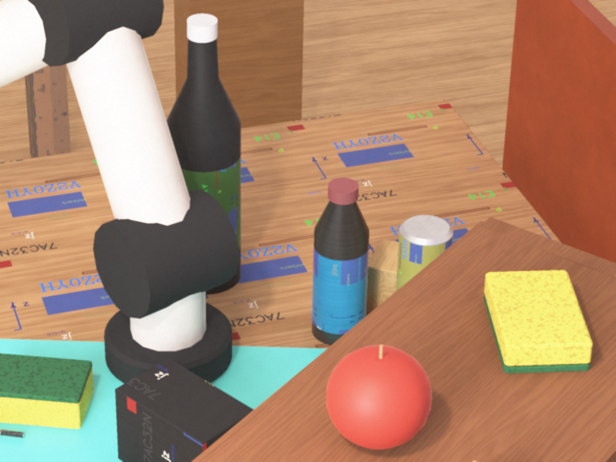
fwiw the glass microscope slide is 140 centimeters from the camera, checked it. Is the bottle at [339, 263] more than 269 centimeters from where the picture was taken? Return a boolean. False
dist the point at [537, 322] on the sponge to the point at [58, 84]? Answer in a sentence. I'd say 222 centimeters.
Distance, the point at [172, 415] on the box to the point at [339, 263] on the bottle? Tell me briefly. Straight line: 27 centimeters.
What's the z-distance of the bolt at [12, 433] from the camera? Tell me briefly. Around 174 centimeters.
